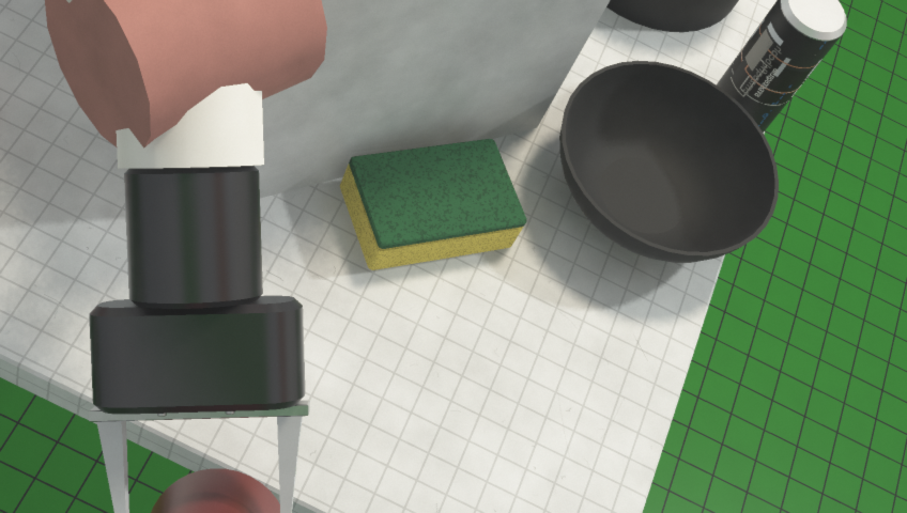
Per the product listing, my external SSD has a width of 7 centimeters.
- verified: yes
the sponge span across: 8 centimeters.
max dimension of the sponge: 12 centimeters.
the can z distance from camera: 105 centimeters.
